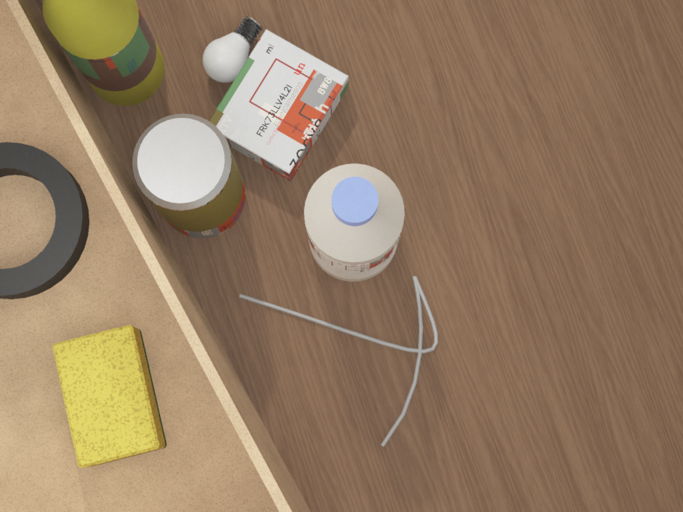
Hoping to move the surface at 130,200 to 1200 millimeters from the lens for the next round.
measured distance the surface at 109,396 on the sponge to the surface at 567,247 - 359 millimeters
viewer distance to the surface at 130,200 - 768 millimeters
